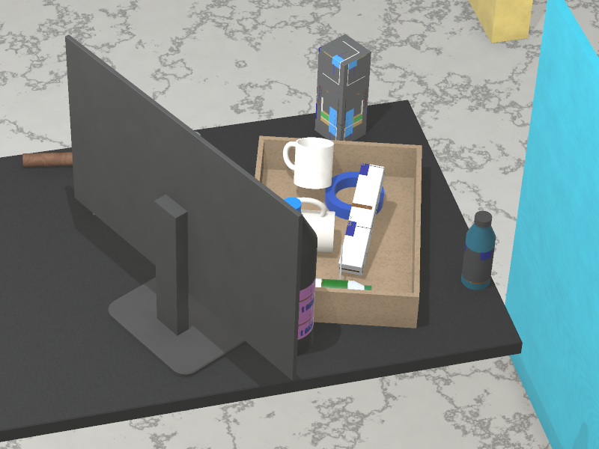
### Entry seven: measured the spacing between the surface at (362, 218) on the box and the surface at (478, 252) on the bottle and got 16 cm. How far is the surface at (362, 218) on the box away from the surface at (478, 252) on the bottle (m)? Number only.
0.16

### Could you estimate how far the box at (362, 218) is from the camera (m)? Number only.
2.57

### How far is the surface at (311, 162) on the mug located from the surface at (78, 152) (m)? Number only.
0.32

